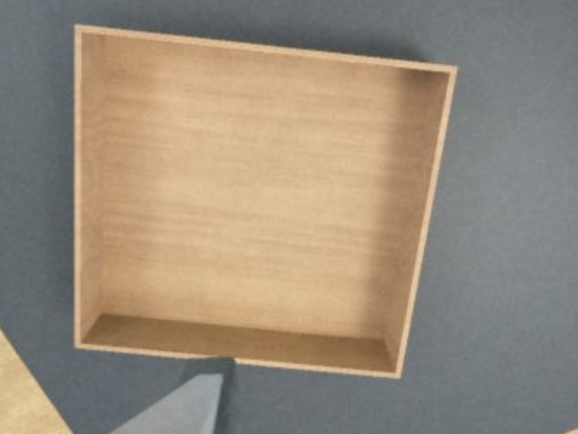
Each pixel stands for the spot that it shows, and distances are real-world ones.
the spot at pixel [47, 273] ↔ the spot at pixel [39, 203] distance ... 6 centimetres
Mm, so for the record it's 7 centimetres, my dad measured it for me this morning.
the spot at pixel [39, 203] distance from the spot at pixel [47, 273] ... 7 centimetres
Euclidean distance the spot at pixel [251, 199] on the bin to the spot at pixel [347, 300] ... 14 centimetres
